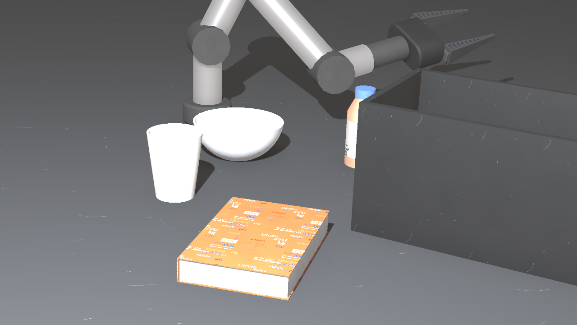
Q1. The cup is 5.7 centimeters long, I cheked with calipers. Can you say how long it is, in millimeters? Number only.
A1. 57

